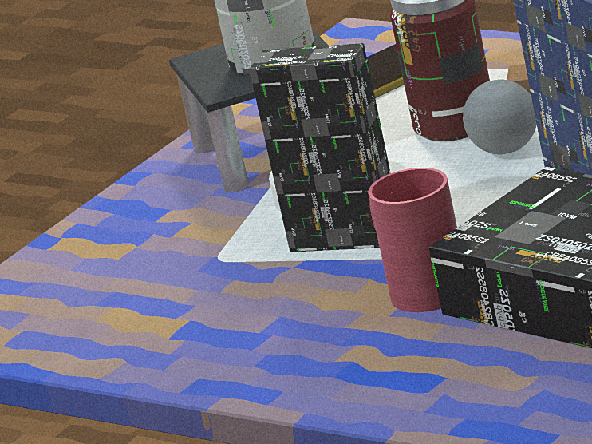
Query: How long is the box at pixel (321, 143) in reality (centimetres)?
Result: 18 centimetres.
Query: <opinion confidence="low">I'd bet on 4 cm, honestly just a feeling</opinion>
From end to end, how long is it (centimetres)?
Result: 18 centimetres.
